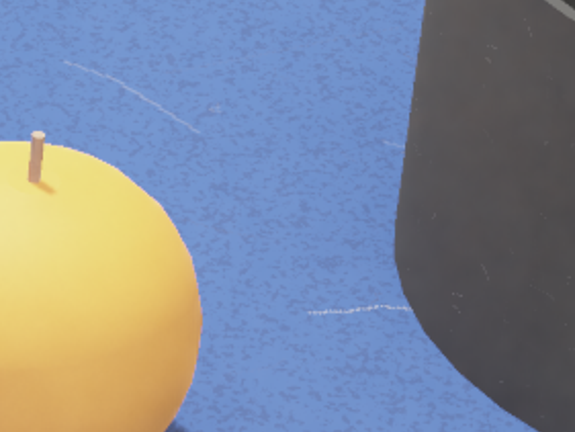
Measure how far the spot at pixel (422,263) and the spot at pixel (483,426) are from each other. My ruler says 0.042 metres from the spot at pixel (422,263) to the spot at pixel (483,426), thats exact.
0.042 metres
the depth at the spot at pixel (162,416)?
0.853 metres
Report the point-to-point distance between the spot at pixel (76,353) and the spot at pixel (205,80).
0.187 metres
